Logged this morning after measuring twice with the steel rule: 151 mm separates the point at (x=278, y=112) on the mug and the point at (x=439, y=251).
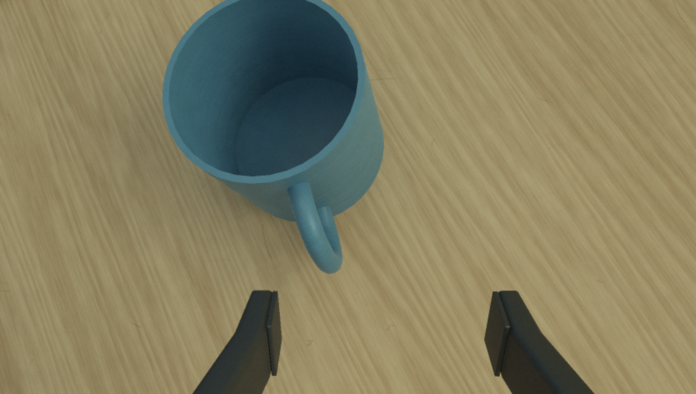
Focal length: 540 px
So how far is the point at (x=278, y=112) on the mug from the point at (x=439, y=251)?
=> 151 mm
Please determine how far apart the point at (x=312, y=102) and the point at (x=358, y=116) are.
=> 121 mm
